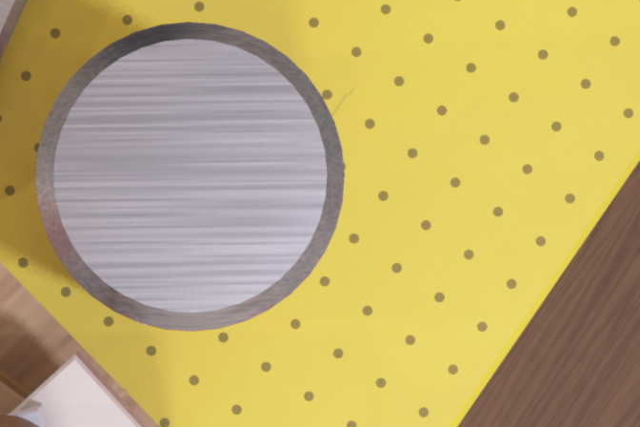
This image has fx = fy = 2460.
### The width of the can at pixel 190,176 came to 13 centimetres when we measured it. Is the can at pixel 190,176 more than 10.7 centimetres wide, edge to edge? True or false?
true

